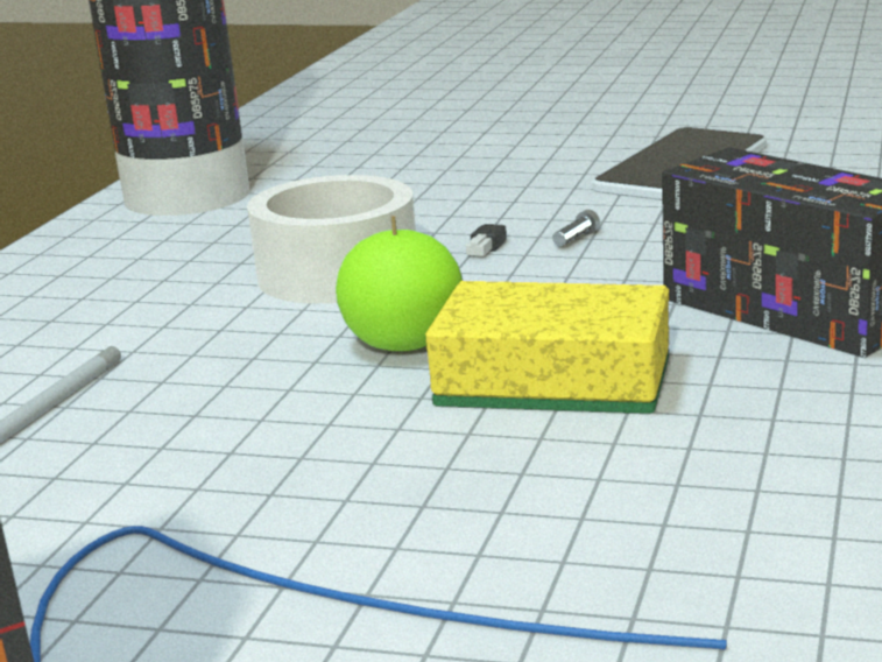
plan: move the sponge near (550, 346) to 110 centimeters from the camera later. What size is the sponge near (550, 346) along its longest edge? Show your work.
Distance ~ 72.0 cm
Edges: (426, 344), (669, 349)
Size in pixels = sqrt((669 - 426)**2 + (349 - 344)**2) = 243 px
Focal length ~ 1470 px
True size = distance * size in pixels / focal length = 72.0 * 243 / 1470 = 11.9 cm
